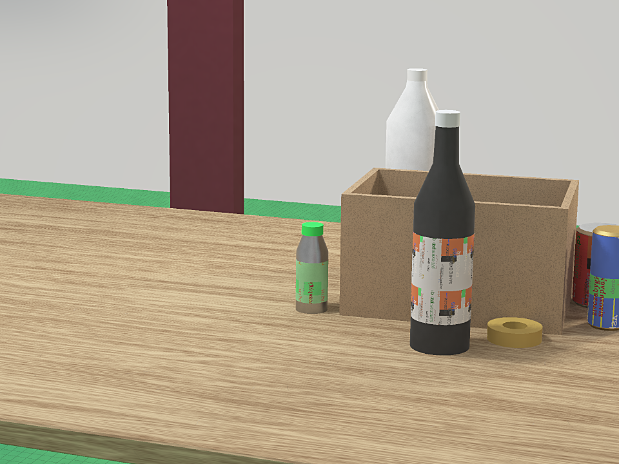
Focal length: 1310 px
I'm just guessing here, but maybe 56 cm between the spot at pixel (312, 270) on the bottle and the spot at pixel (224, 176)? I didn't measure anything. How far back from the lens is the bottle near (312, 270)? roughly 179 cm
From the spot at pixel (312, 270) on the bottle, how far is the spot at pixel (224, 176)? roughly 164 cm
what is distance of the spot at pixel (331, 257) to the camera roughly 210 cm
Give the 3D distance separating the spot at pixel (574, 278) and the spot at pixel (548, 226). roughly 19 cm
